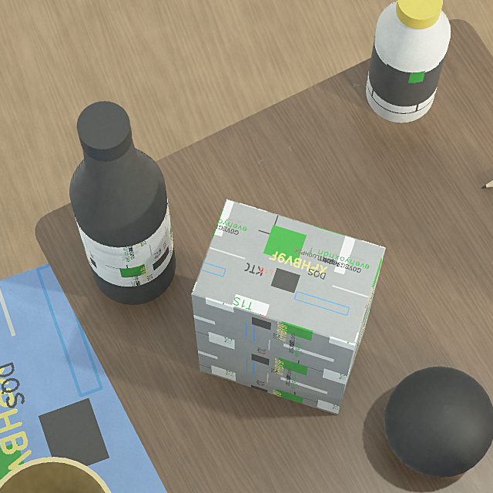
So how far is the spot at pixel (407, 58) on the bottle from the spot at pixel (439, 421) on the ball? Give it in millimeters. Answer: about 248 millimetres
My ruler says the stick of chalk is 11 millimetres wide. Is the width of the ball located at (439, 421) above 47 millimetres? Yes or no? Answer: yes
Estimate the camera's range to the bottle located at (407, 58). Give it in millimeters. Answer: about 971 millimetres
